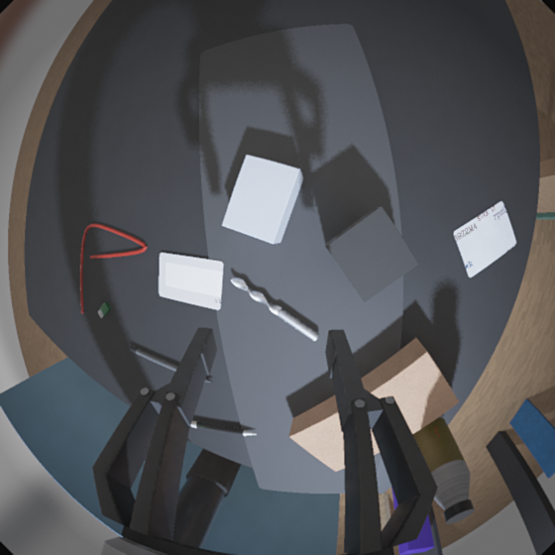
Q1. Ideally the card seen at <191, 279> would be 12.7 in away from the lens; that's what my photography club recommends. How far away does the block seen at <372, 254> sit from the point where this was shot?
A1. approximately 6.5 in

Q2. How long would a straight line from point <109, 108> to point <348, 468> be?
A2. approximately 19.5 in

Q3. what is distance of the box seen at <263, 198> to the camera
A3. approximately 7.6 in

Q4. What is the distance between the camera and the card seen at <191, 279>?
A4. approximately 10.1 in

